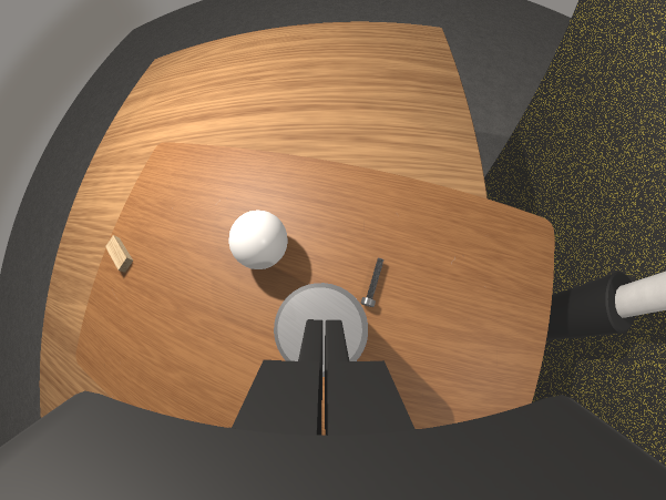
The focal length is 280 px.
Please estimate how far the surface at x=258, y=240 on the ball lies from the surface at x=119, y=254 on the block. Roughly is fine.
27 cm

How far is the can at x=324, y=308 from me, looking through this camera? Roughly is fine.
18 cm

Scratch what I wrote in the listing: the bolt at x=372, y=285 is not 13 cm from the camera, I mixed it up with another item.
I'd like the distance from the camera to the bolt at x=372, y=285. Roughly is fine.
30 cm

